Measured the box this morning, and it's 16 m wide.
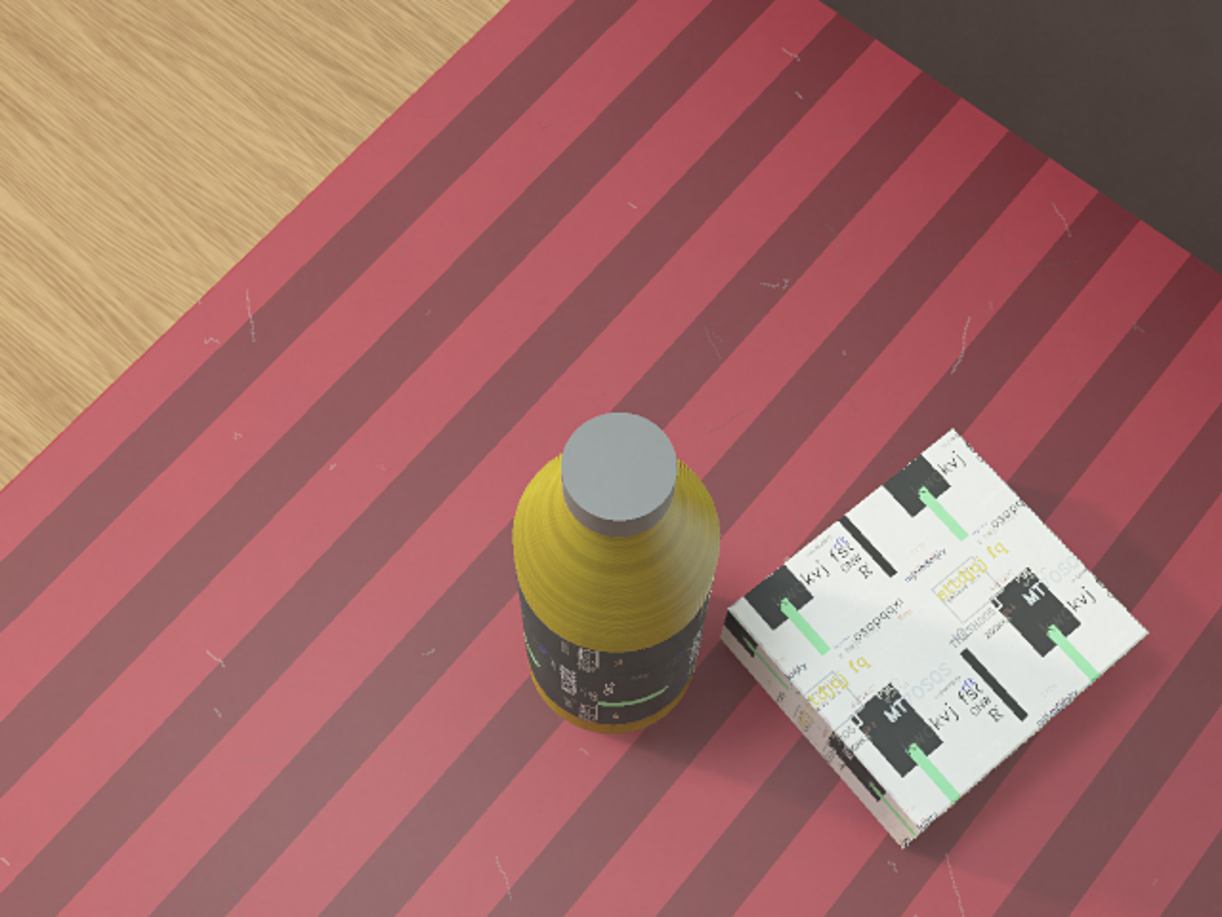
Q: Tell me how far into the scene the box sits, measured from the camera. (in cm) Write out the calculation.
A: 16 m can't be right, so I'll go by the picture.
True size ≈ 10.9 cm
Edge pixels: (805, 737), (1046, 528)
Apparent size = √((1046 - 805)² + (737 - 528)²) = 319 px
Focal length ≈ 1740 px
Distance = focal length · true size / apparent size = 1740 · 10.9 / 319 = 59.5 cm
